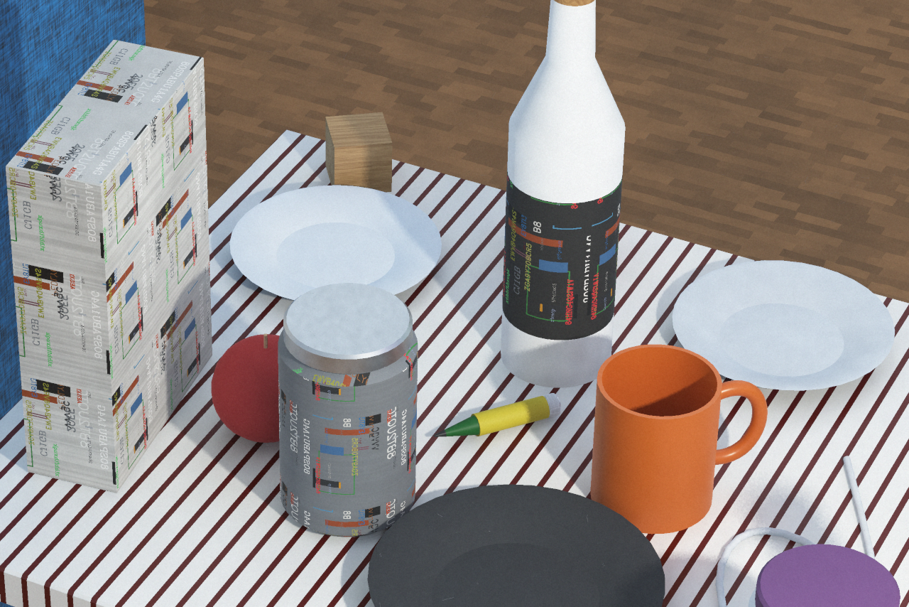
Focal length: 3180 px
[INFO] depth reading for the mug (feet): 6.5
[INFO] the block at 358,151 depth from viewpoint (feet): 7.6
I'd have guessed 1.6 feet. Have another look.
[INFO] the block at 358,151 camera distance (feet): 7.6
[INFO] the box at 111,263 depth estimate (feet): 6.4
